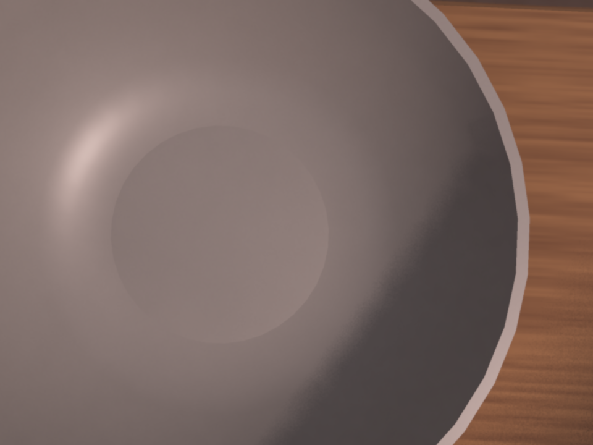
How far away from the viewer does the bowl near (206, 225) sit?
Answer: Its depth is about 9.8 inches.
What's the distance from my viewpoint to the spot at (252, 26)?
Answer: The spot at (252, 26) sits about 9.2 inches away.
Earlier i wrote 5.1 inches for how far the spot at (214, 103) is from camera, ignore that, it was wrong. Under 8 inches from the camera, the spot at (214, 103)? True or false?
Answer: false
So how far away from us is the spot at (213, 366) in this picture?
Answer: 9.7 inches from the camera.
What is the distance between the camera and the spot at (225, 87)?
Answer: Looks like 9.7 inches.
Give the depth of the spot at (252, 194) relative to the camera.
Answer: Maybe 9.8 inches.
